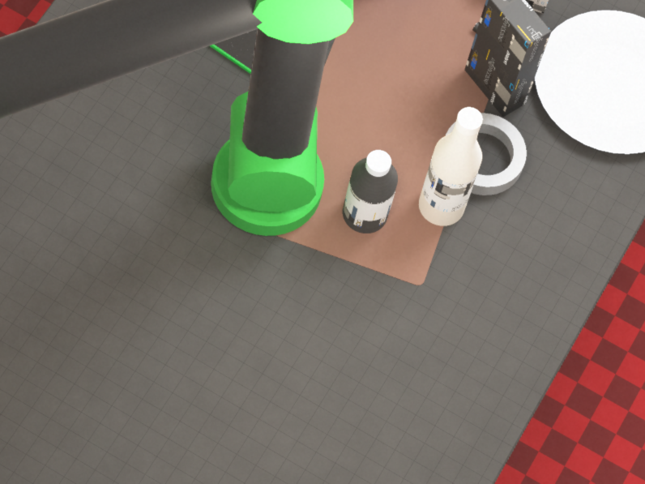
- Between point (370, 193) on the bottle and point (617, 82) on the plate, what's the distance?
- 0.43 metres.
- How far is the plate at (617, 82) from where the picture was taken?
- 3.17 metres.
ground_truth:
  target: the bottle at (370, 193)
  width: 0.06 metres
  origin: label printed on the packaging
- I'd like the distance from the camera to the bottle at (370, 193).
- 3.12 metres.
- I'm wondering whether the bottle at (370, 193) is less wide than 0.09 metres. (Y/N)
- Y.
